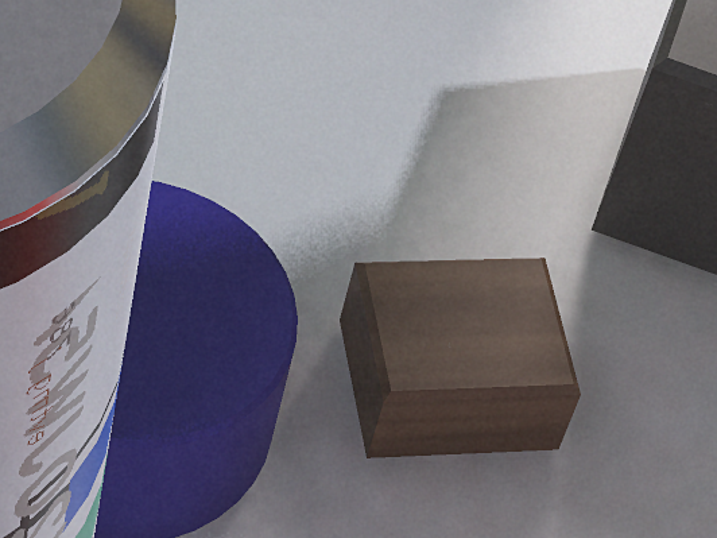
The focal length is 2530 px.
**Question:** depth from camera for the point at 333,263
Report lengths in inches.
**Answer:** 13.7

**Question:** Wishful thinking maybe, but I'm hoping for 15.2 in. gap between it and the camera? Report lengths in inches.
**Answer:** 13.7

